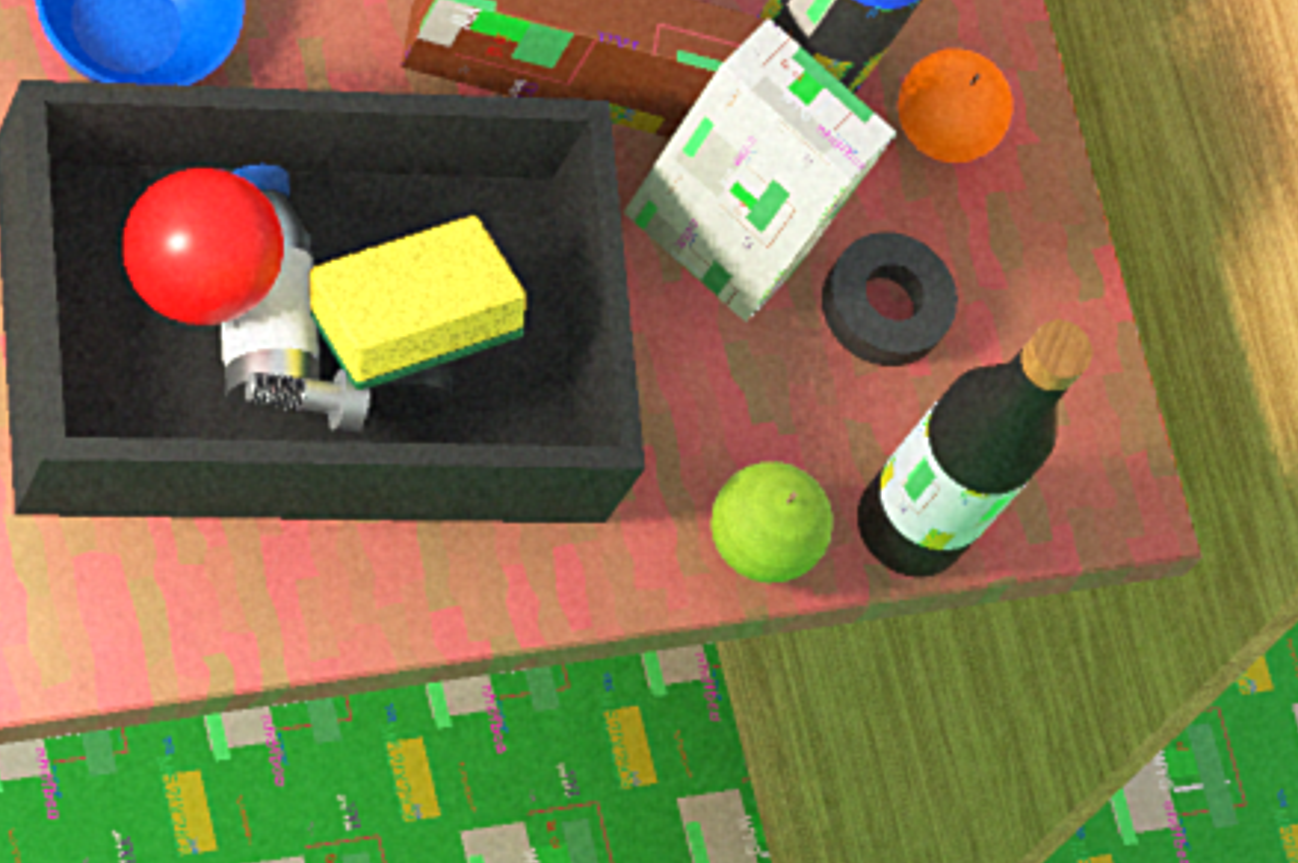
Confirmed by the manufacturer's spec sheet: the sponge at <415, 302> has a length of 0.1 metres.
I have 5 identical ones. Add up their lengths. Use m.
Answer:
0.5 metres
